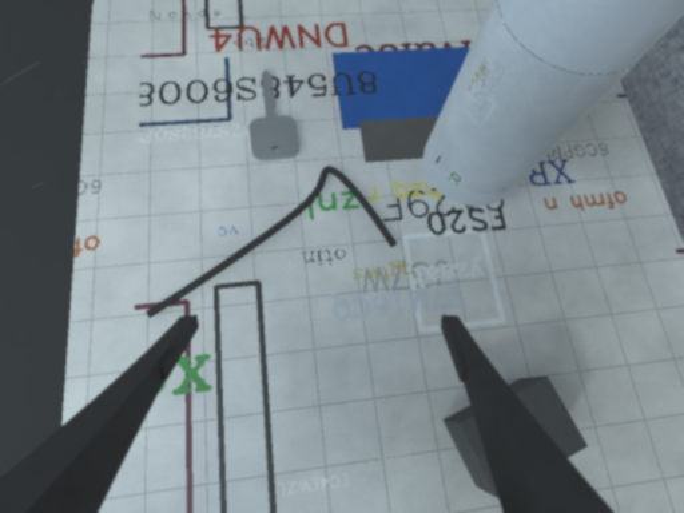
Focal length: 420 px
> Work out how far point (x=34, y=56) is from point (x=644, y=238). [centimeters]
36 centimeters
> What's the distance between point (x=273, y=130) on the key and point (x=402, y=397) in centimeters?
16 centimeters
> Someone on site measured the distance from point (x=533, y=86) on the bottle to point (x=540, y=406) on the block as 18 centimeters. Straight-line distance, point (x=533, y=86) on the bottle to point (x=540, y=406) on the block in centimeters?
18 centimeters
